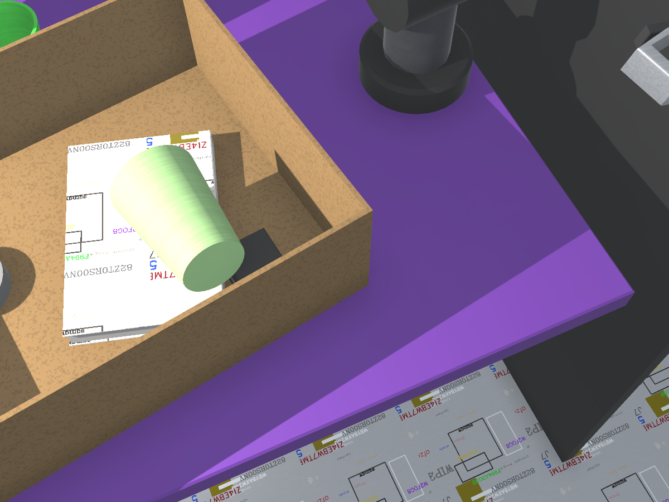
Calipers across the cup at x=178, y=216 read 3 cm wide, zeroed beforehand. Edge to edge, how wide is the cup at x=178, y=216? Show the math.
Real span ≈ 3.0 cm (as stated)
There's nothing to calculate: the width is 3.0 cm.
